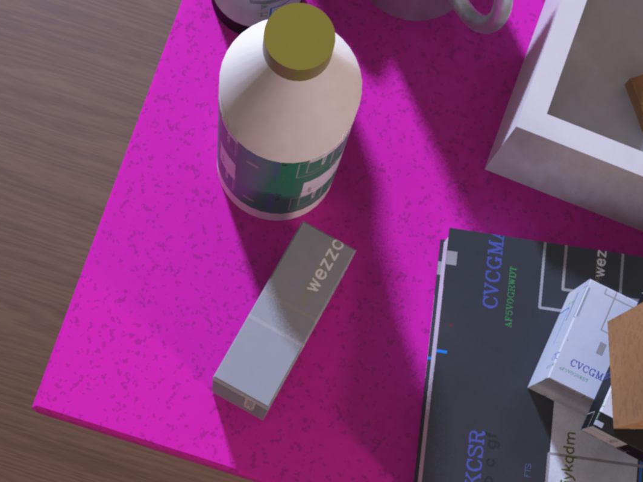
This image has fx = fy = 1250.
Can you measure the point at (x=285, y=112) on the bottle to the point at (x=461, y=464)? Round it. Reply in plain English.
The point at (x=285, y=112) on the bottle and the point at (x=461, y=464) are 21 cm apart.

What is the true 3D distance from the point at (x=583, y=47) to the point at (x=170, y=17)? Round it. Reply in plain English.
The point at (x=583, y=47) and the point at (x=170, y=17) are 76 cm apart.

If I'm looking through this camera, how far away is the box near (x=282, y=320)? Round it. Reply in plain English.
Along the camera's viewing axis, the box near (x=282, y=320) is 61 cm out.

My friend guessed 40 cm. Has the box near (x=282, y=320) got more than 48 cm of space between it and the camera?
Yes

